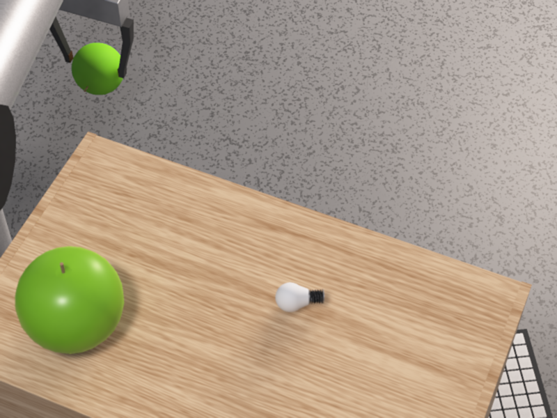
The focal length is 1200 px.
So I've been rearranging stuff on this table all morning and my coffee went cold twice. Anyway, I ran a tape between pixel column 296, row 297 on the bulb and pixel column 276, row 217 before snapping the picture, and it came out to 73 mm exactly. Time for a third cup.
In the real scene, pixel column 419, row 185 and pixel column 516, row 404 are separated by 313 mm, point to point.
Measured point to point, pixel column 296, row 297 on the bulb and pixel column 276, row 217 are 73 mm apart.
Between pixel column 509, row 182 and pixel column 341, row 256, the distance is 760 mm.
